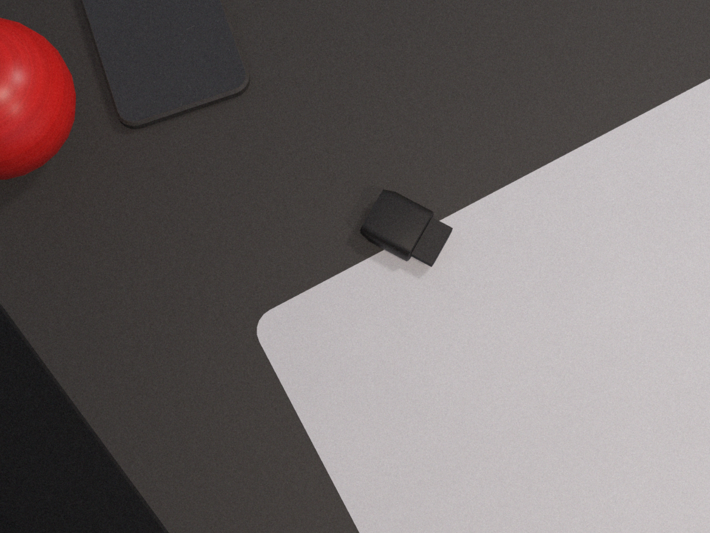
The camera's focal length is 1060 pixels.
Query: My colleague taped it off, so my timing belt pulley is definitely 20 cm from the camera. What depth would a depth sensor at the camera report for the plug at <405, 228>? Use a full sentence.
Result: The plug at <405, 228> has a depth from the camera of 55.7 cm.
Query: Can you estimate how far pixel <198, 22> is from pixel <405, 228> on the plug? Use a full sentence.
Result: The distance from pixel <405, 228> on the plug to pixel <198, 22> is 16.9 cm.
